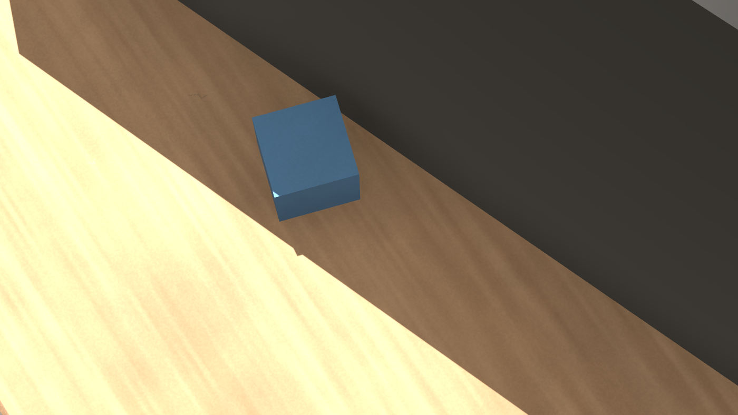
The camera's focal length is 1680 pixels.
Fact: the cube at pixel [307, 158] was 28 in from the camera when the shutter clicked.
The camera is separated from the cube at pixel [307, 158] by 28 in.
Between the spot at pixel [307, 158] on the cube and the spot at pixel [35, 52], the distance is 5.7 in.
